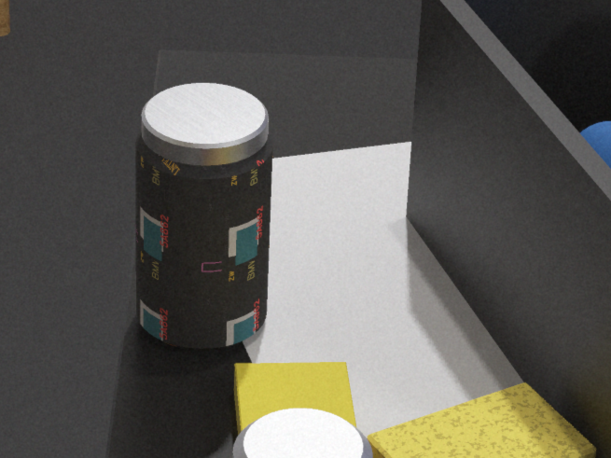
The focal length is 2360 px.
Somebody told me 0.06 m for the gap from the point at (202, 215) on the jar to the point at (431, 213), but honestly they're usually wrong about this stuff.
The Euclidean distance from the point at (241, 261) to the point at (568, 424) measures 0.21 m.
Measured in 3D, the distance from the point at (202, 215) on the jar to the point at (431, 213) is 0.2 m.
